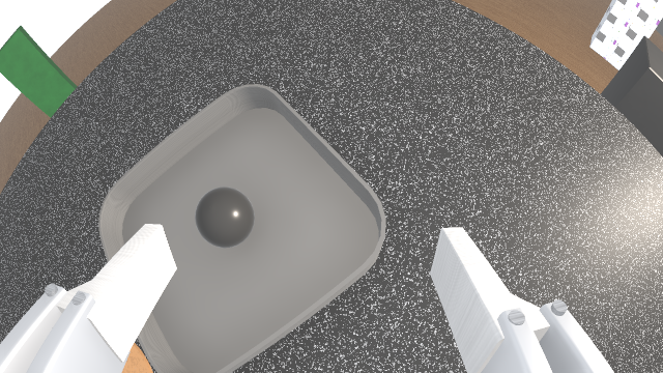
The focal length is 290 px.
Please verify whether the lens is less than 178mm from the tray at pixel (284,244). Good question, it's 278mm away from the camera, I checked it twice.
No
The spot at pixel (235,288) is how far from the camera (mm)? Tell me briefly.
264mm.
